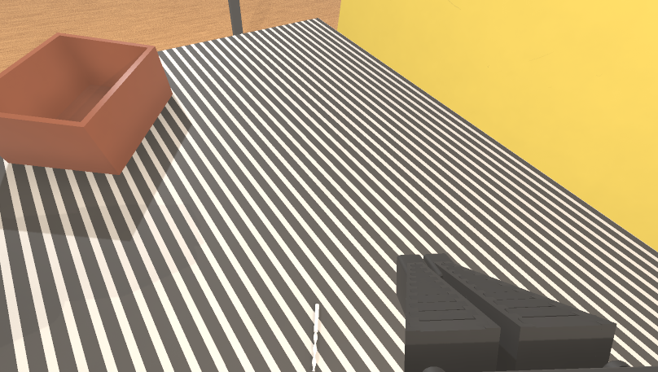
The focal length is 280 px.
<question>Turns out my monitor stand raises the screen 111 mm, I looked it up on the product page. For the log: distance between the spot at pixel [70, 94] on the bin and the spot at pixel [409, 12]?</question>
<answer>620 mm.</answer>
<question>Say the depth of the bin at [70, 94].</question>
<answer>402 mm.</answer>
